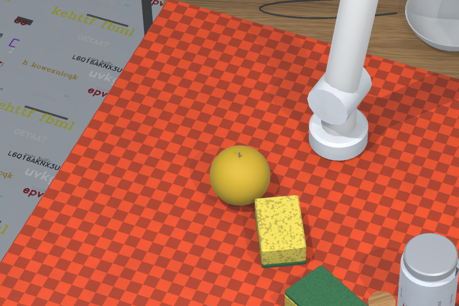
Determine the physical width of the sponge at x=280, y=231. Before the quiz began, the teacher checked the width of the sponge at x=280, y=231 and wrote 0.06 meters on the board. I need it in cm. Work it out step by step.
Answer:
True size ≈ 6.0 cm (as stated)
No estimate is needed, so the answer is 6.0 cm.
